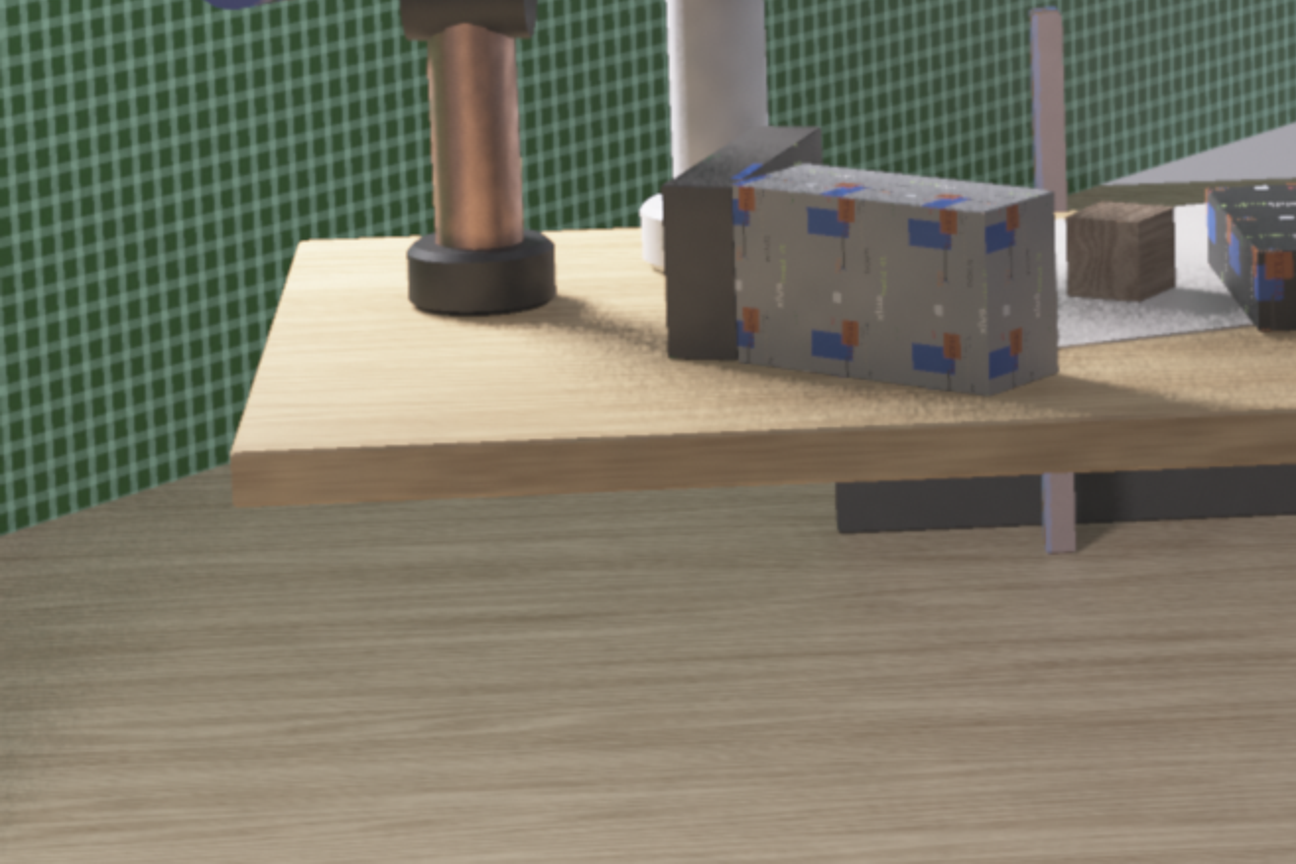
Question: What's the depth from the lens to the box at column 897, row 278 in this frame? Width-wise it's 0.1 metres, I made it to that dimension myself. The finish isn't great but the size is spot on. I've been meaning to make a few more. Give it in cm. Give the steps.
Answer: True span = 10.0 cm (given)
Opposite edges: (884, 383), (907, 175)
Apparent span = sqrt((907 - 884)**2 + (383 - 175)**2) = 209 px
Focal length ~ 5400 px
Distance = focal length * true span / apparent span = 5400 * 10.0 / 209 = 258.4 cm
